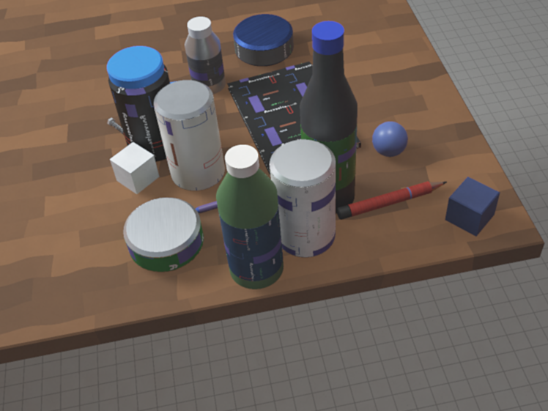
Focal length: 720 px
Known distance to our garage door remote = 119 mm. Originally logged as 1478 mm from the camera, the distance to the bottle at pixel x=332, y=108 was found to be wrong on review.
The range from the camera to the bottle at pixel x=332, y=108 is 715 mm.
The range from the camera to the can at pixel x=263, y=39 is 999 mm.
